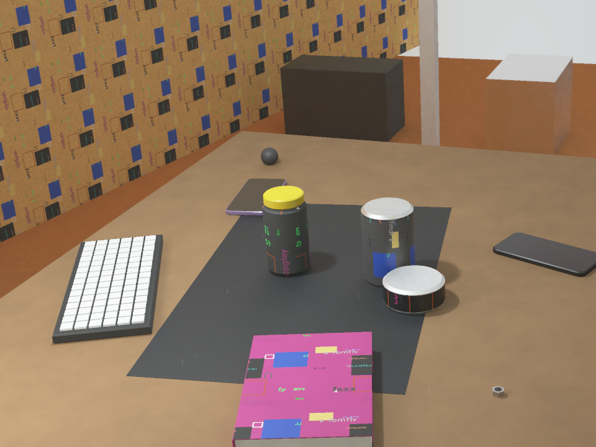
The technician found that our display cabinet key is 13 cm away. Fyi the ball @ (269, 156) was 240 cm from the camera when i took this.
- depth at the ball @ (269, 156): 240 cm.
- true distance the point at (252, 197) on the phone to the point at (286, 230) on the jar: 41 cm.
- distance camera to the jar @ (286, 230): 182 cm.
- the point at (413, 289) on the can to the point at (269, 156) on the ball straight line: 81 cm.
